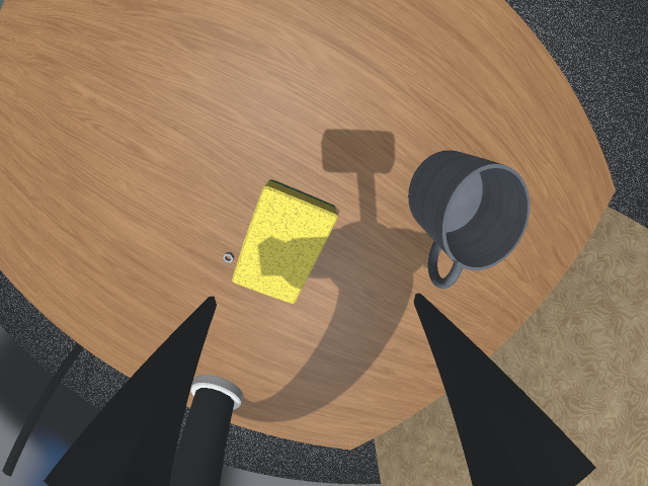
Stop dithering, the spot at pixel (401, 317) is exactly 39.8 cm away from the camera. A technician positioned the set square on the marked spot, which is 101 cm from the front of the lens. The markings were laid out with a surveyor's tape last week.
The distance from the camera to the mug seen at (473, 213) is 31.7 cm.
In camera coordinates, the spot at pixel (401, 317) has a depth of 39.8 cm.
